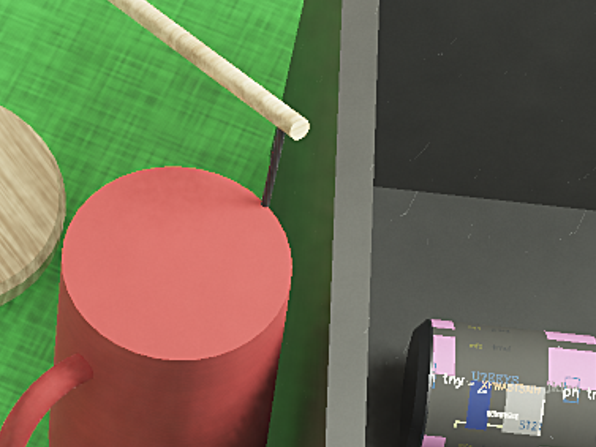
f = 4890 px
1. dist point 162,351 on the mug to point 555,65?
1 ft.
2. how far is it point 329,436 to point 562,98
1 ft.
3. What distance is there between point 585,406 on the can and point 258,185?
0.6 ft.
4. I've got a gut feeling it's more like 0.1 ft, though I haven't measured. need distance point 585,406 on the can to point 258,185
0.6 ft.
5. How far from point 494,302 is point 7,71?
0.7 ft.
